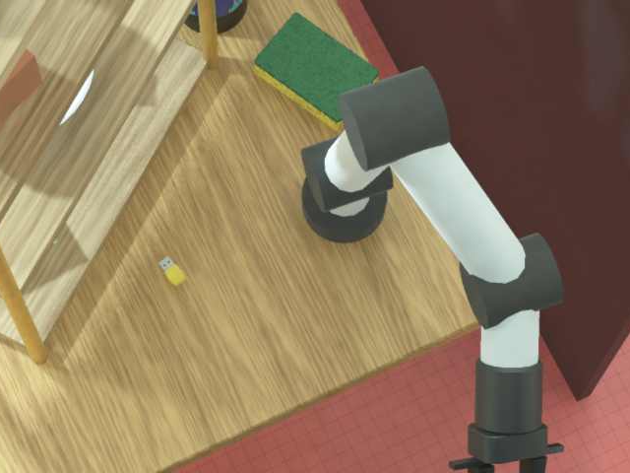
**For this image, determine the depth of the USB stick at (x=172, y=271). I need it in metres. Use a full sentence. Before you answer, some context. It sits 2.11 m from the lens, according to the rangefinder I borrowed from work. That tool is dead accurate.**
Relative to the camera, the USB stick at (x=172, y=271) sits at a depth of 2.11 m.

